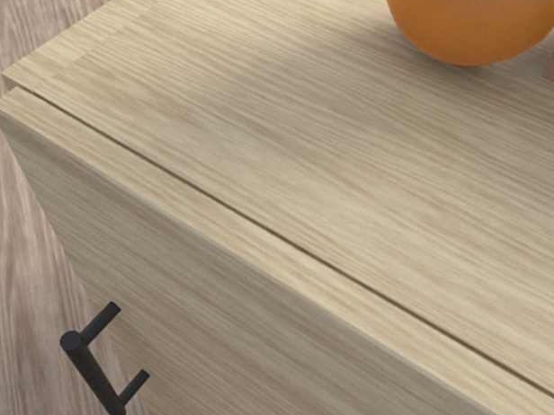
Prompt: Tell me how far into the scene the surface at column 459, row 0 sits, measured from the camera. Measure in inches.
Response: 7.6 in

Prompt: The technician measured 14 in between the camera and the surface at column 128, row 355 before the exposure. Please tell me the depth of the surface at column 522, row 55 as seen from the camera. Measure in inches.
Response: 8.6 in

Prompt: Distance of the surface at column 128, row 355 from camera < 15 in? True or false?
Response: true

